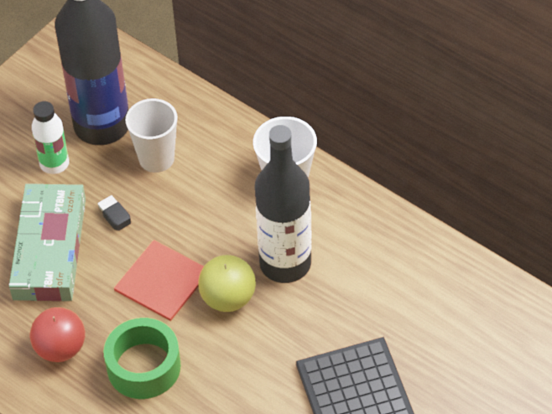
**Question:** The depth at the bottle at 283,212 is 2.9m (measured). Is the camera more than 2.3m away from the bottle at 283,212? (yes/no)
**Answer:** Yes.

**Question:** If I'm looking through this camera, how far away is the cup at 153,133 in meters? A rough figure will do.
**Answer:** 3.2m.

